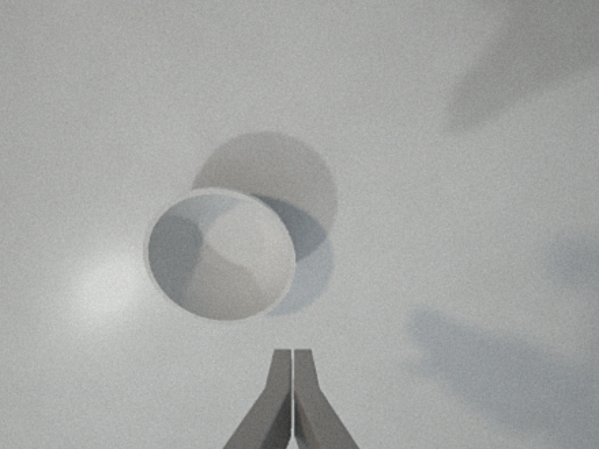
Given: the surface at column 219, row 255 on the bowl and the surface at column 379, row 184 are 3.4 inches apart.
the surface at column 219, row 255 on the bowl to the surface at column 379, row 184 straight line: 3.4 inches.
